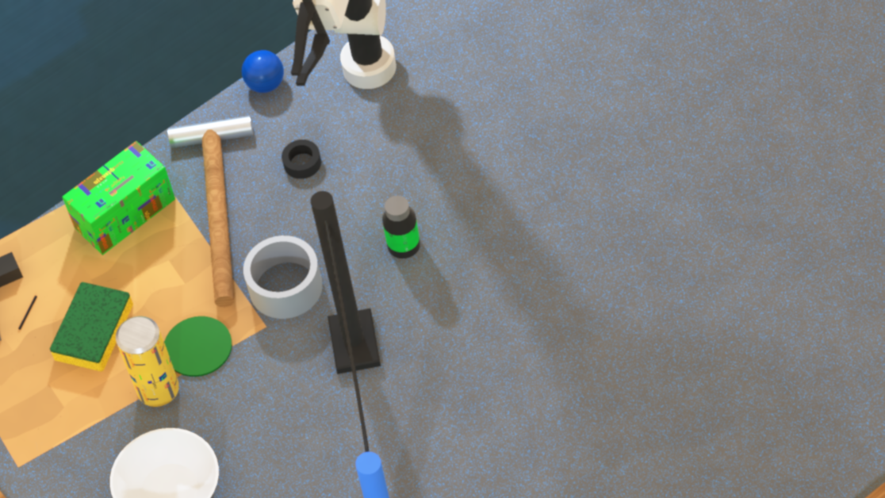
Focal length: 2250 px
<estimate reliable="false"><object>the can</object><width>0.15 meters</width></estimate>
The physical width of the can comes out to 0.05 meters.
